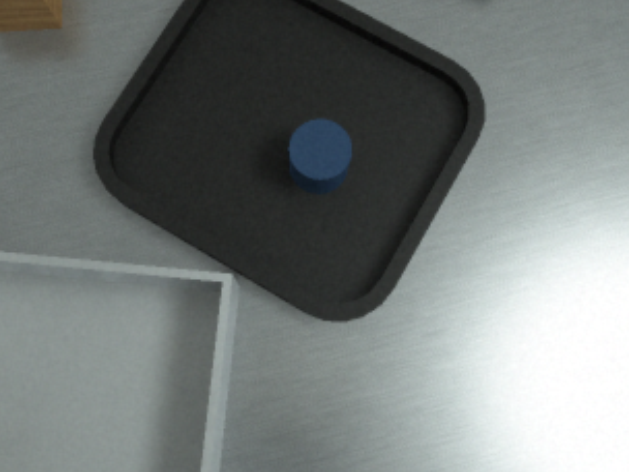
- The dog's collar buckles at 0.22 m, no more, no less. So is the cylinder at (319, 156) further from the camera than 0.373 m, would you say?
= no
